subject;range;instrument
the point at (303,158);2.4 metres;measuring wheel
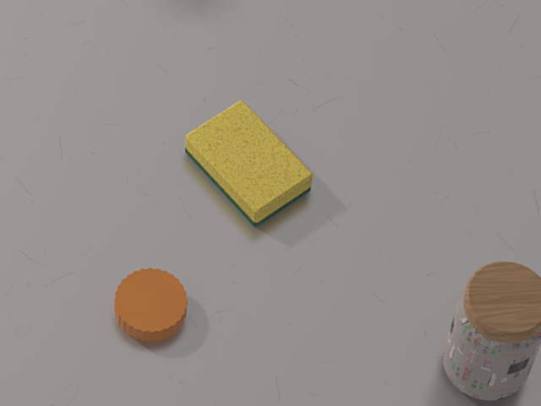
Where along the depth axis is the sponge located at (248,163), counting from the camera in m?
2.35
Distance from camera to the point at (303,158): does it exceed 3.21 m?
no
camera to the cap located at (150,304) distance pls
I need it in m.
2.26
